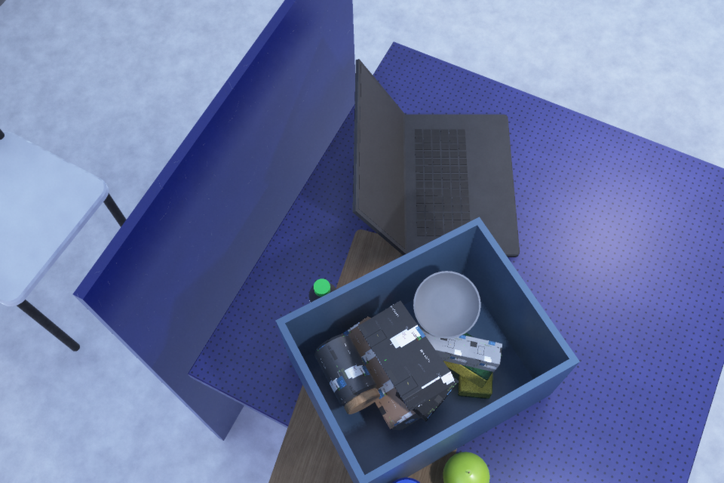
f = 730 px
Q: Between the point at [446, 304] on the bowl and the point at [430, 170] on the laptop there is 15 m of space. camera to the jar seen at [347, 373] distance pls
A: 49.6 inches
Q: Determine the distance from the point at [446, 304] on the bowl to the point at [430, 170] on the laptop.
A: 15 m can't be right. It looks like about 15 inches.
